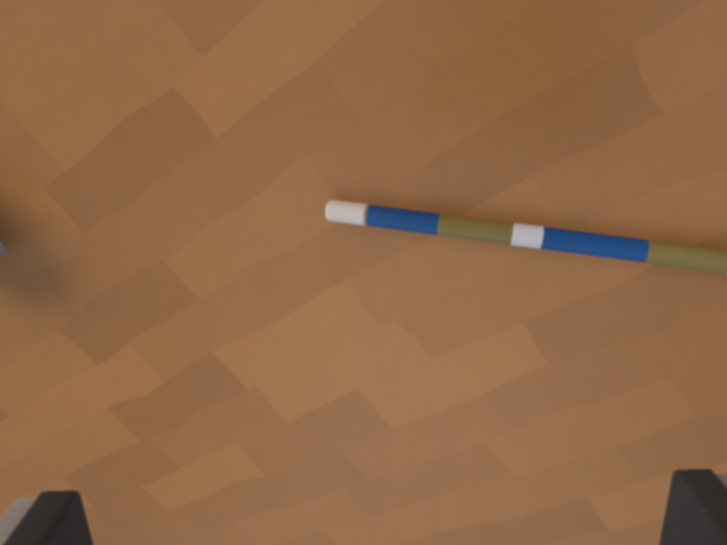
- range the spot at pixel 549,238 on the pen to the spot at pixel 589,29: 6 cm
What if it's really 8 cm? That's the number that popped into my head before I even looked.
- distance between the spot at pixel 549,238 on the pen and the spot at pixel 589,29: 6 cm
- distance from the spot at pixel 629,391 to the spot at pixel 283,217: 14 cm
